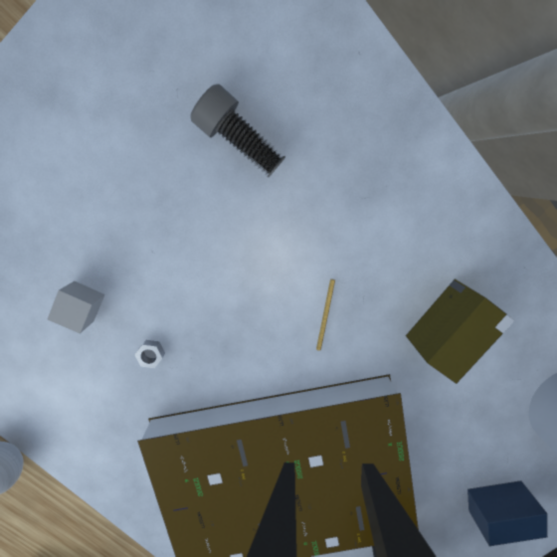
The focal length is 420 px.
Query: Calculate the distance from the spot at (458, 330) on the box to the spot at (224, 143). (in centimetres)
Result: 21 centimetres
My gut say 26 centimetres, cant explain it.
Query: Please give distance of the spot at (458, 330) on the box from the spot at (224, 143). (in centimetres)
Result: 21 centimetres
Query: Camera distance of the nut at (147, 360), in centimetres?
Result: 34 centimetres
